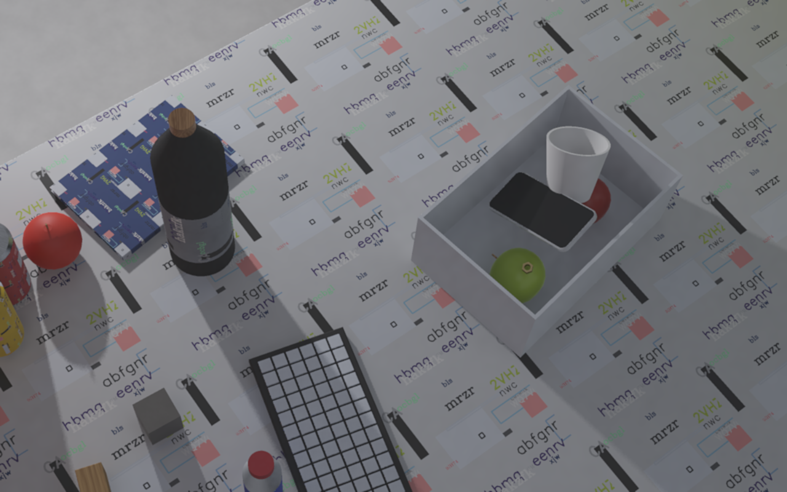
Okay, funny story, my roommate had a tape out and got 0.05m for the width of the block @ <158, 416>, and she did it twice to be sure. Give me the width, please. 0.05m
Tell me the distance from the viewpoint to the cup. 1.72m
